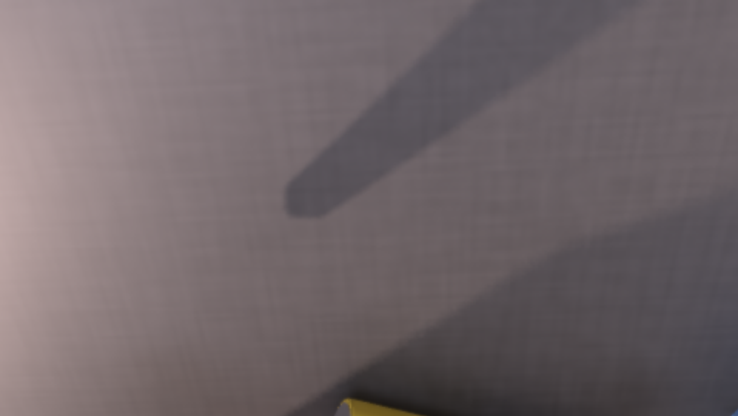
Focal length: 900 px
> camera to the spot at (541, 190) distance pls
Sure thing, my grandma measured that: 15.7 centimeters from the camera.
15.7 centimeters.
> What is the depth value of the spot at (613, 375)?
18.7 centimeters.
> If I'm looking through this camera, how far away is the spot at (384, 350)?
18.3 centimeters.
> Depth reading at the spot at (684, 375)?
18.7 centimeters.
